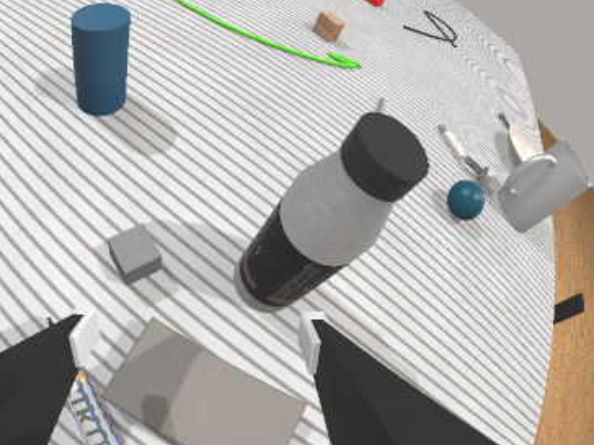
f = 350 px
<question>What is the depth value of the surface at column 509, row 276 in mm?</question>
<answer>339</answer>
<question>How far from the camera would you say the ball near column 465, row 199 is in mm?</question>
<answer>310</answer>
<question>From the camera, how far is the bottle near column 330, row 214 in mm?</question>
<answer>128</answer>
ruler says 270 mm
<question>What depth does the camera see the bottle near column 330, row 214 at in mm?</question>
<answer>270</answer>
